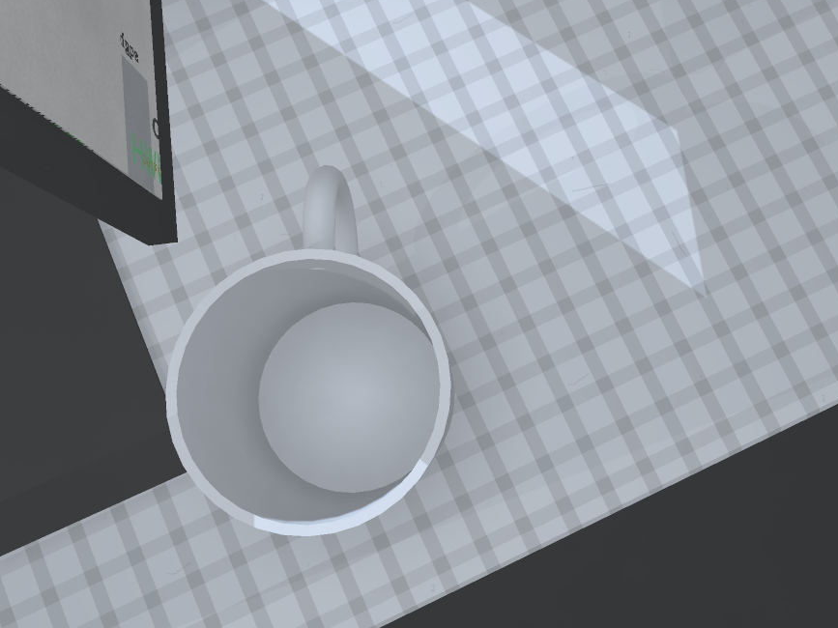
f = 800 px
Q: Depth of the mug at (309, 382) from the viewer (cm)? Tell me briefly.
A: Looks like 31.3 cm.
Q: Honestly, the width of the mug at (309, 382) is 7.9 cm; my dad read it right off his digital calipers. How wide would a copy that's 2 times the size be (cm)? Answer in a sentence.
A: That comes to 15.8 cm.
